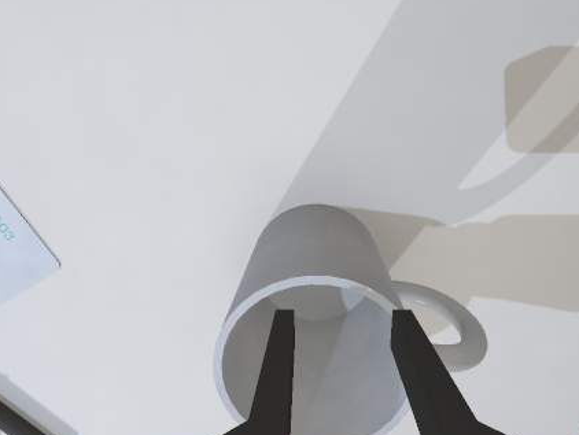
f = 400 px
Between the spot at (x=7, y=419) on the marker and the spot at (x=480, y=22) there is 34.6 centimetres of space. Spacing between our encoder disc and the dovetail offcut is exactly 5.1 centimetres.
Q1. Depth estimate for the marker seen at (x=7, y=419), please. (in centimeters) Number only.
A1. 25.3

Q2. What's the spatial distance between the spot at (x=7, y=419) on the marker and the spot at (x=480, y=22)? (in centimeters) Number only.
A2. 34.6

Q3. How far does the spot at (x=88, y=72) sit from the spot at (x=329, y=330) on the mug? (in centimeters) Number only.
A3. 18

